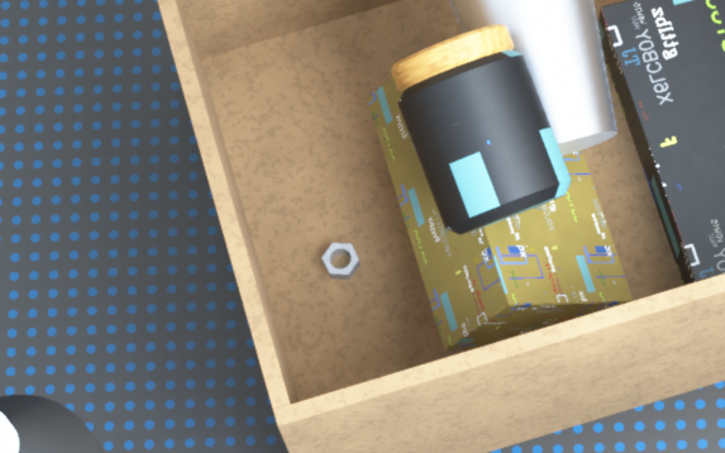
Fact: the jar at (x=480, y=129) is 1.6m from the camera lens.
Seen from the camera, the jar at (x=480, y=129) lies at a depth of 1.6m.
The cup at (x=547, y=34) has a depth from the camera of 1.67m.
